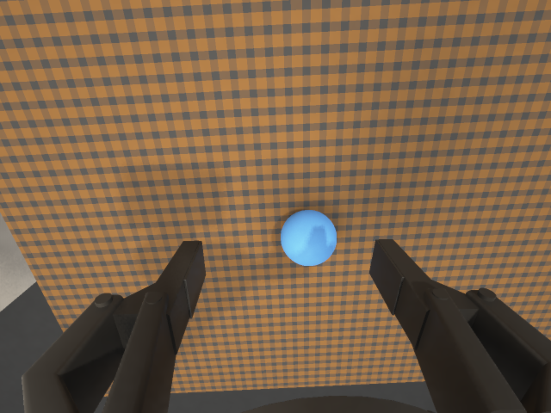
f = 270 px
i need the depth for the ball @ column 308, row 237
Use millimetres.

Roughly 185 millimeters

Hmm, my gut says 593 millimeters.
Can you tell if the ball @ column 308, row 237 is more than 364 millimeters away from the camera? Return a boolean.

False

